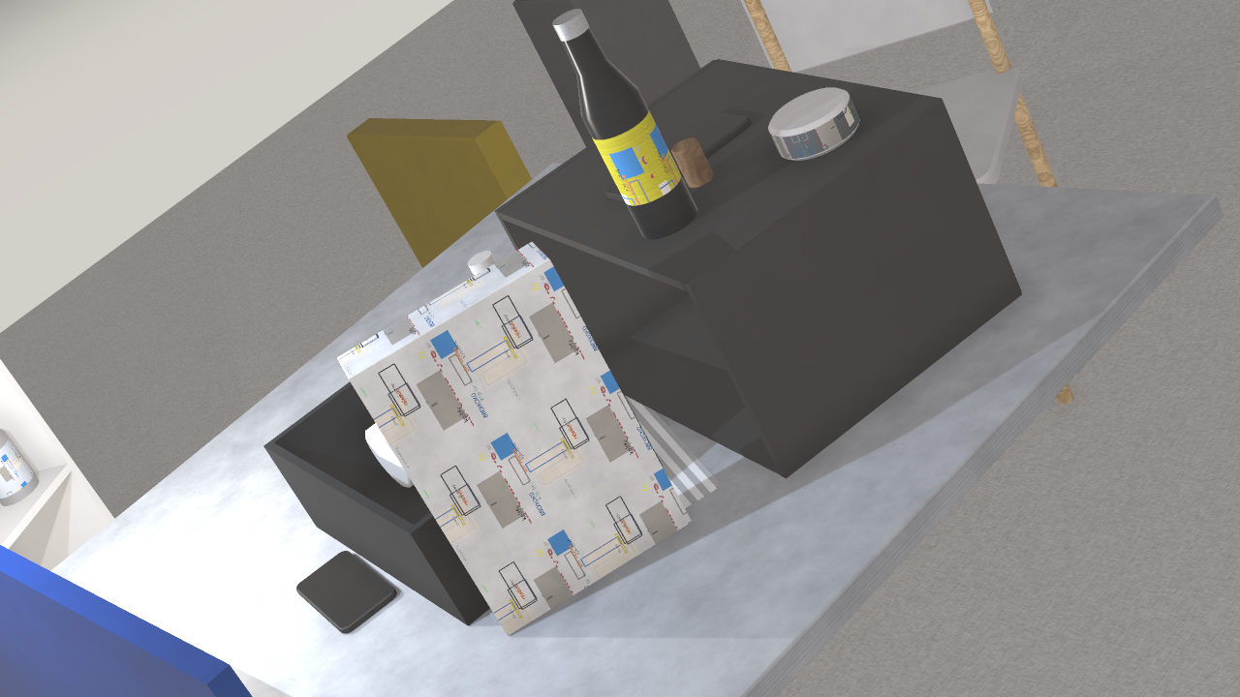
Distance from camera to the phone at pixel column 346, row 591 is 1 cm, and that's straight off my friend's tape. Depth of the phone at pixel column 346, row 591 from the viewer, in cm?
1 cm can't be right. It looks like about 201 cm.
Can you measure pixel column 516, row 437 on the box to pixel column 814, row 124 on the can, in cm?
41 cm.
